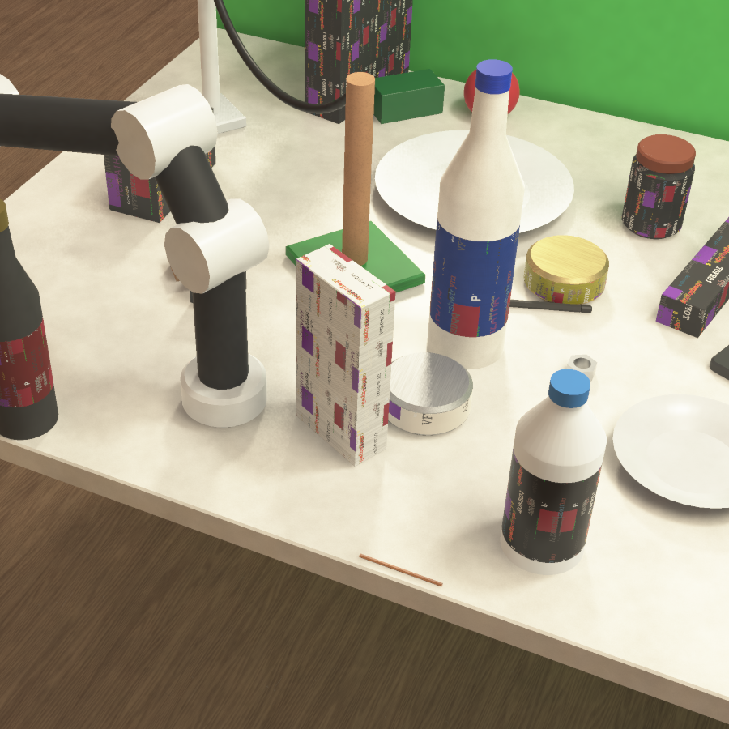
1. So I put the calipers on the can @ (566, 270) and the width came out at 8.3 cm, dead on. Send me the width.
8.3 cm.
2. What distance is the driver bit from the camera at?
Roughly 105.8 cm.
